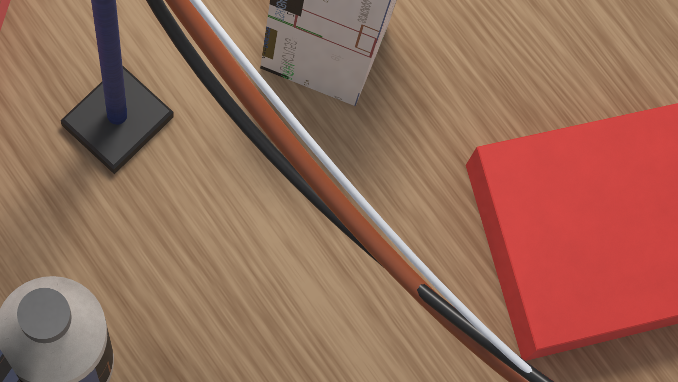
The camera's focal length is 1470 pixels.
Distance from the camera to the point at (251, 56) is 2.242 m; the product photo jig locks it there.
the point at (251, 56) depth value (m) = 2.242
